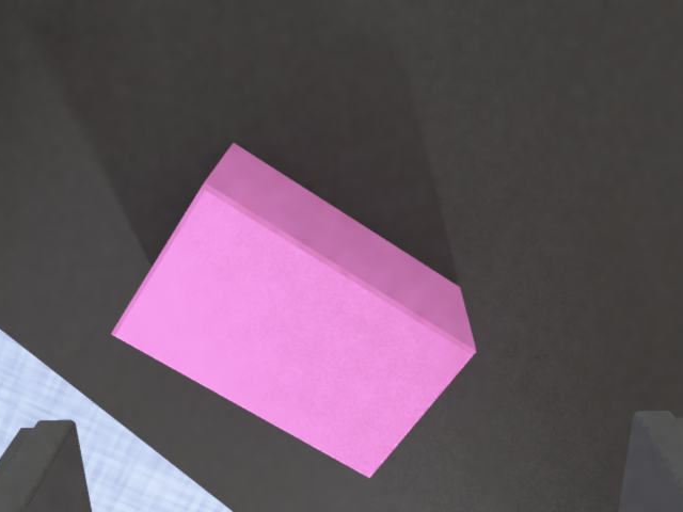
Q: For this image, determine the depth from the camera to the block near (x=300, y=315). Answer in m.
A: 0.203 metres from the camera.
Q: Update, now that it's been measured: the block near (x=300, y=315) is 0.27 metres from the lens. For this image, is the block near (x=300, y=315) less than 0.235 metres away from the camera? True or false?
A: false
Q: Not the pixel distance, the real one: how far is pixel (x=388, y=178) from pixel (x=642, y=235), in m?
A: It comes to 0.113 metres.
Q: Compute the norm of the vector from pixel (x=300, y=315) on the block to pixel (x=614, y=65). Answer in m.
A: Straight line: 0.157 metres.
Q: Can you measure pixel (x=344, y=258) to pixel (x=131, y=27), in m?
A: Straight line: 0.124 metres.
